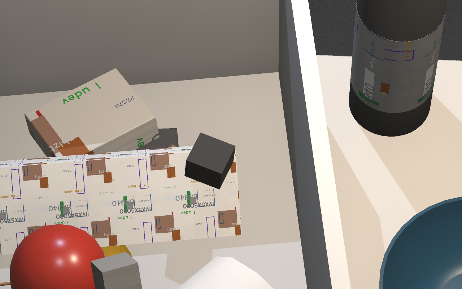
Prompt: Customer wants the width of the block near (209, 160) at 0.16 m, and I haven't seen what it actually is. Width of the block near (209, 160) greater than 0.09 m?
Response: No.

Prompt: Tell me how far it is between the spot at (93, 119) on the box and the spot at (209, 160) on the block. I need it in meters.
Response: Approximately 0.17 m.

